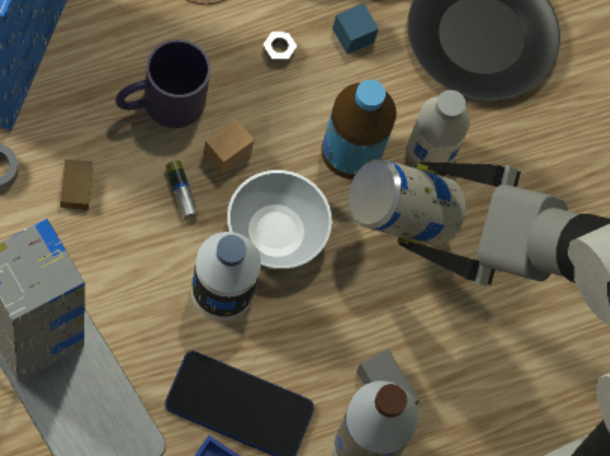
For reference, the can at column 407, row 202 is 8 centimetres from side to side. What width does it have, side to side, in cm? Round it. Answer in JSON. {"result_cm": 8}
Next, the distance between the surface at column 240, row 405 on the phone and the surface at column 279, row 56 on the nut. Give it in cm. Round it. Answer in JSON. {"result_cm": 45}
